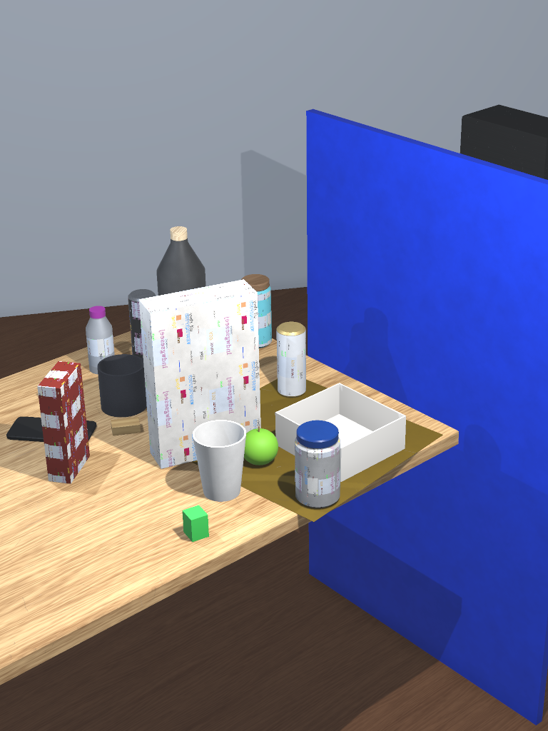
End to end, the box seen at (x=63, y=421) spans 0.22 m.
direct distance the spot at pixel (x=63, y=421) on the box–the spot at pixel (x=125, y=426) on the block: 0.22 m.
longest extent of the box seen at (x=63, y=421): 0.22 m.
